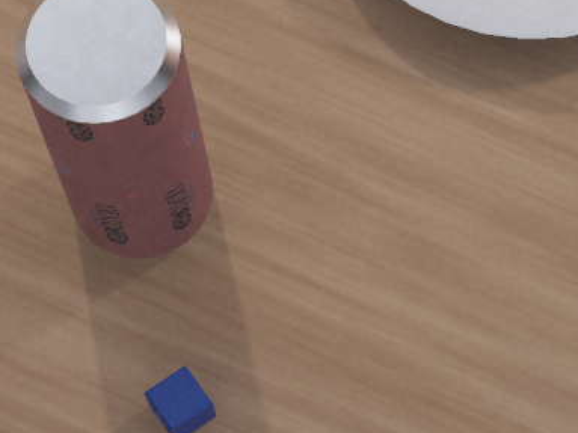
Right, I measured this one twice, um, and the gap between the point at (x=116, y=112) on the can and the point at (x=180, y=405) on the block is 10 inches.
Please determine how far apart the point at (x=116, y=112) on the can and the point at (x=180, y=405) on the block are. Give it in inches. 10 inches
